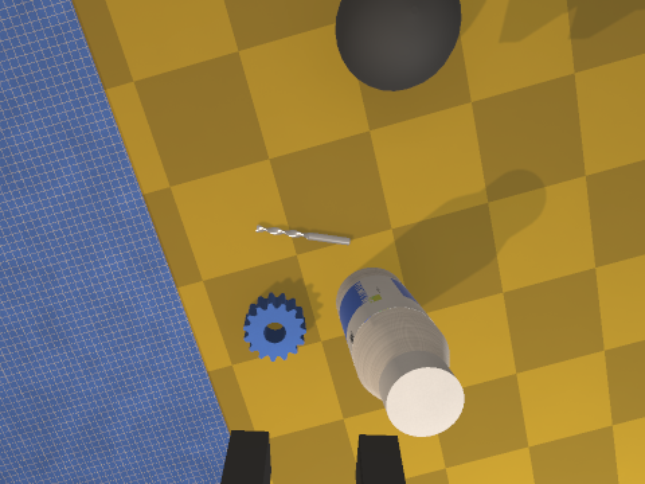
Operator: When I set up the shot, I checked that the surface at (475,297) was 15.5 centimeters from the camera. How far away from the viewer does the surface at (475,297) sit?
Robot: 15.5 centimeters
